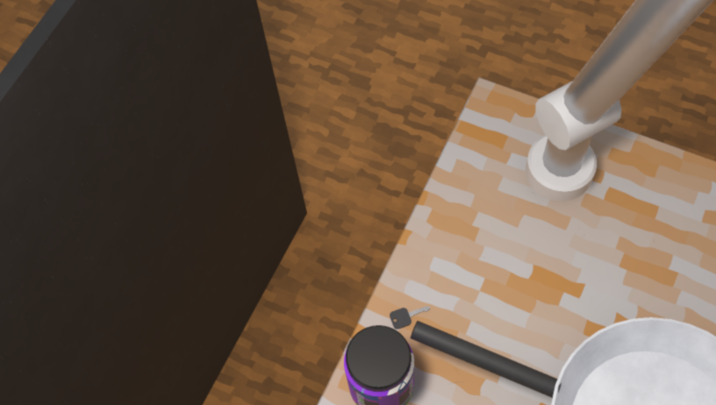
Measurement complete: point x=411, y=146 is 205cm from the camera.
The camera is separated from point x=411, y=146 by 205cm.
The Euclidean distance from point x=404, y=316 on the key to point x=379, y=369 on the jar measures 15cm.
